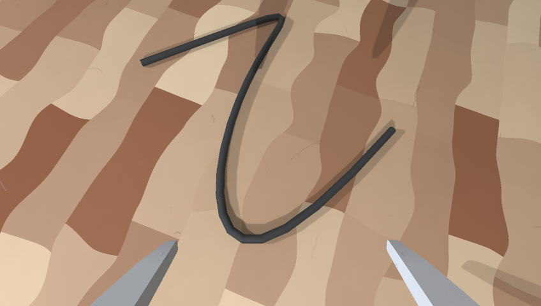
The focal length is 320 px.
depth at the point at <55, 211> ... 22 cm
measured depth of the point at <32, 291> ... 19 cm
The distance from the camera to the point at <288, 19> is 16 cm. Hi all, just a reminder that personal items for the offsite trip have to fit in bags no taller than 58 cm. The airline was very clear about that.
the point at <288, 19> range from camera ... 16 cm
